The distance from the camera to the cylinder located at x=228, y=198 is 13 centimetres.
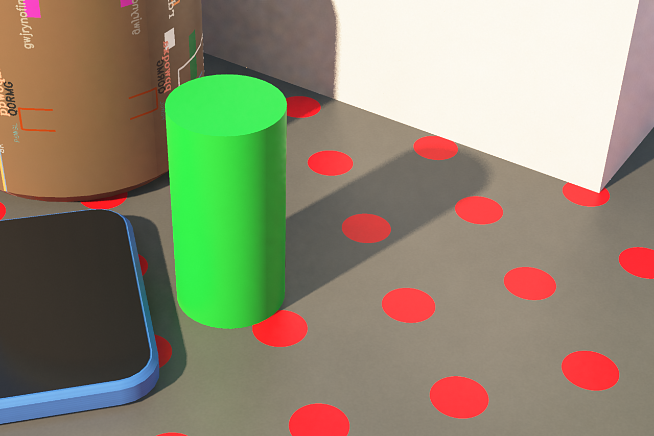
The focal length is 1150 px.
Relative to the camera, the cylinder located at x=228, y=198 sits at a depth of 13 centimetres.
